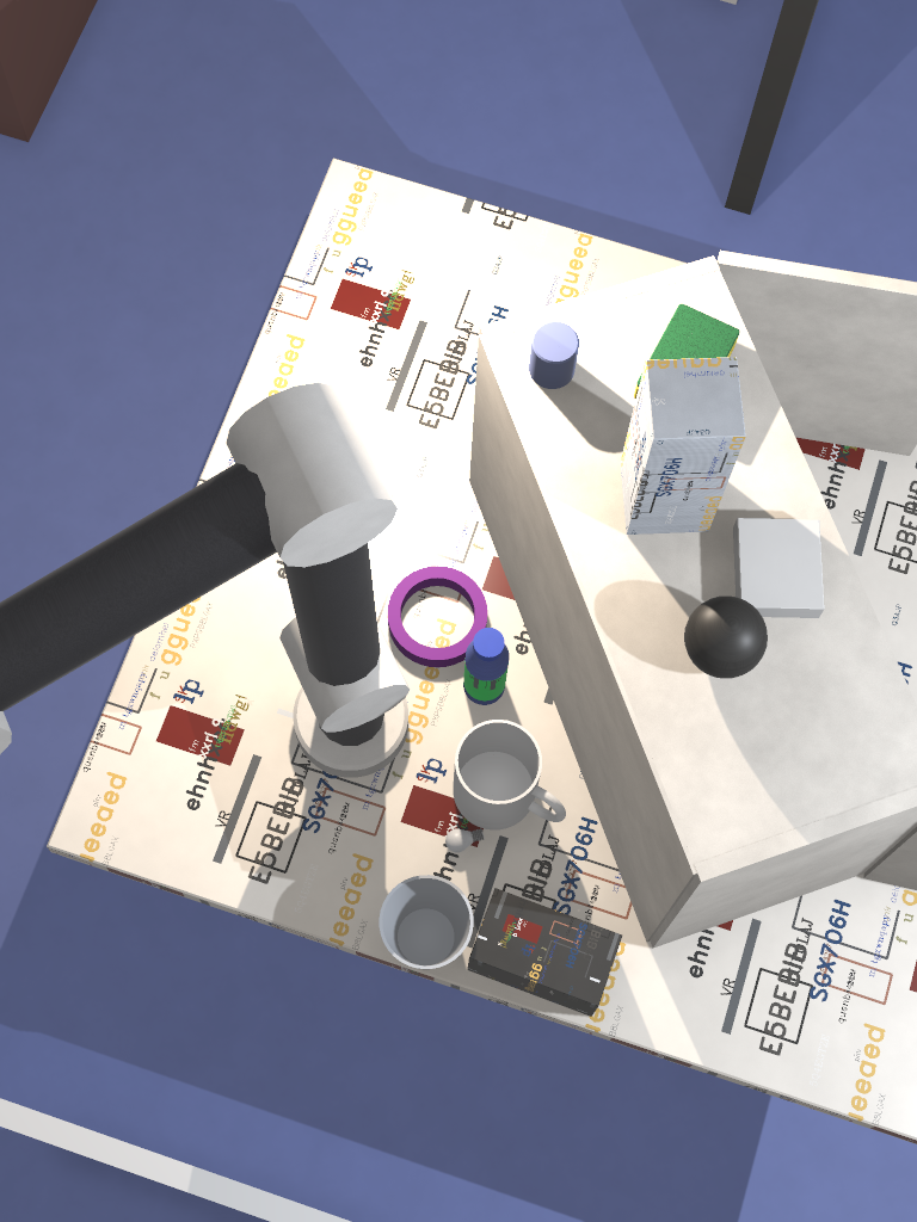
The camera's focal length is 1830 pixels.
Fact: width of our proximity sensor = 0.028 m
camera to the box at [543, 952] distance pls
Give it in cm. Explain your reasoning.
Actual size ≈ 8.6 cm
Endpoints: (529, 993), (559, 911)
Apparent size = √((559 - 529)² + (993 - 911)²) = 87 px
Depth = focal length · actual size / apparent size = 1830 · 8.6 / 87 = 180.9 cm
